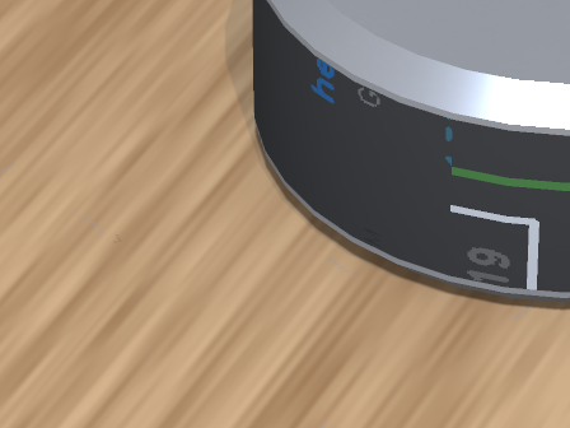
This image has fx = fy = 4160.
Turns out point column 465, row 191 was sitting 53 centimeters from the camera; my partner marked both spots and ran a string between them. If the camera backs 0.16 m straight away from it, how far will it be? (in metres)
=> 0.69 m
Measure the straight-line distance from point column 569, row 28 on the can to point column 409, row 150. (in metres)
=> 0.026 m
